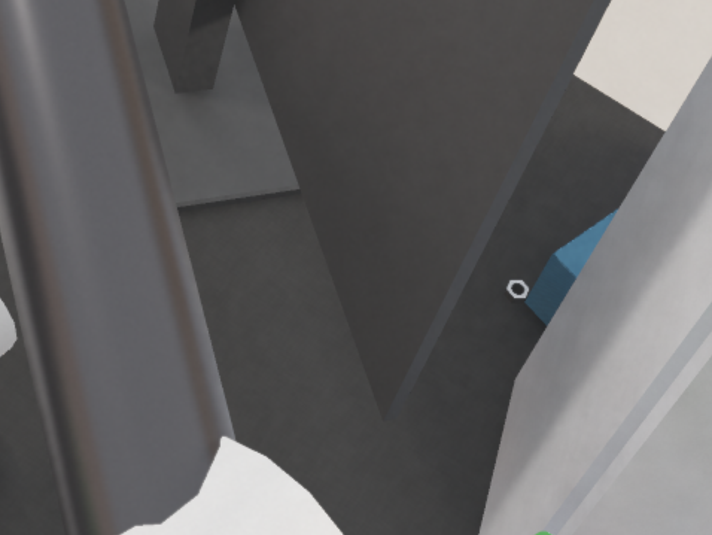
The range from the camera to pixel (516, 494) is 920 mm.
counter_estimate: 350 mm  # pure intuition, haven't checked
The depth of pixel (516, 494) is 920 mm.
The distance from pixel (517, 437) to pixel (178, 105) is 308 mm.
